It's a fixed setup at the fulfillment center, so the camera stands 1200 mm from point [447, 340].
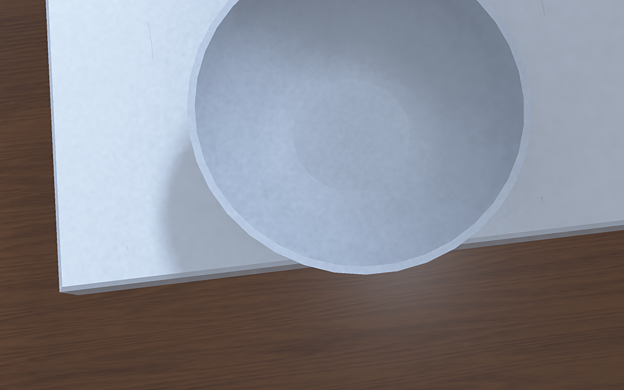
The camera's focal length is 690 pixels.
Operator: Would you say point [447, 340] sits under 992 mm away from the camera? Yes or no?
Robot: No.
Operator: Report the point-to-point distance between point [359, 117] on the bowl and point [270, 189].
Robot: 71 mm.
